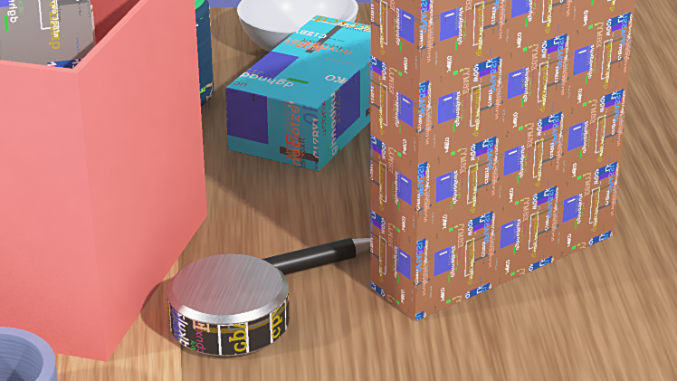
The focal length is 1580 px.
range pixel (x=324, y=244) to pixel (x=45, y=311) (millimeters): 221
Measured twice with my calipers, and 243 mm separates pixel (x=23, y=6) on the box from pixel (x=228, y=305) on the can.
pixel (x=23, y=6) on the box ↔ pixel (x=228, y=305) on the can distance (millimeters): 243
